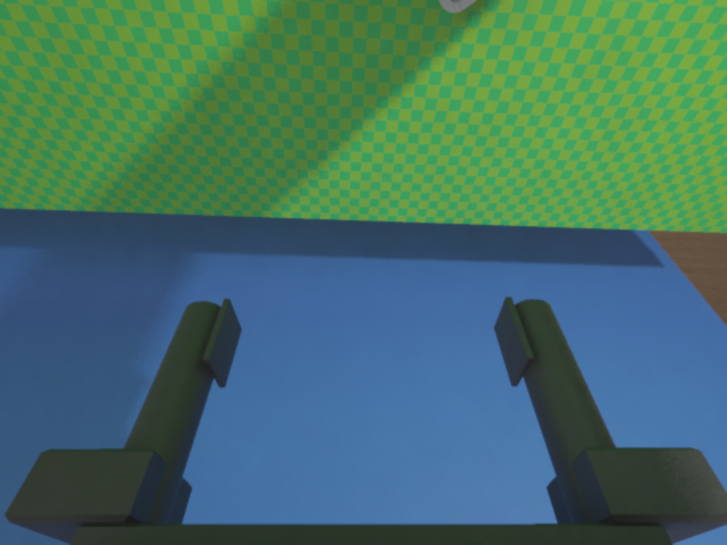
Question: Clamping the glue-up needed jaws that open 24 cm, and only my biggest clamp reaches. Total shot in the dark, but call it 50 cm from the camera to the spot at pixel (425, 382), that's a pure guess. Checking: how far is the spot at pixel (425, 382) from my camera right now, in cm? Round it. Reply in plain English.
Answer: It's roughly 45 cm from the lens.

